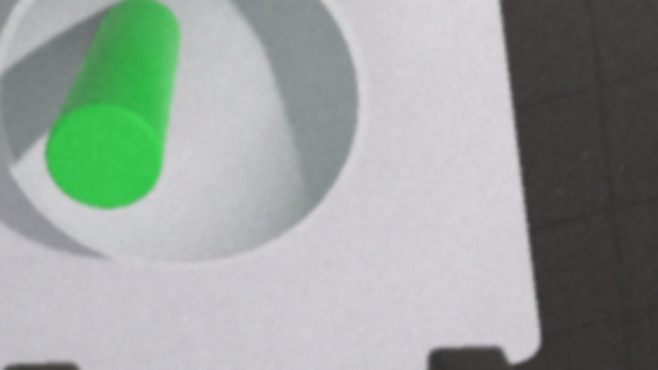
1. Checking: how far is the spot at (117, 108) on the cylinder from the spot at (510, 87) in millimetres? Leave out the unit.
155
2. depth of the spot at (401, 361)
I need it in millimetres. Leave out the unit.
320
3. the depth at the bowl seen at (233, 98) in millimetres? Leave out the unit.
250
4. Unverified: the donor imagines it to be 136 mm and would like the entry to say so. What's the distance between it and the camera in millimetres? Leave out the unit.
250
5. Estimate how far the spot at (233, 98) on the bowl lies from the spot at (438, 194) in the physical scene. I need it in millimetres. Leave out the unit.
84
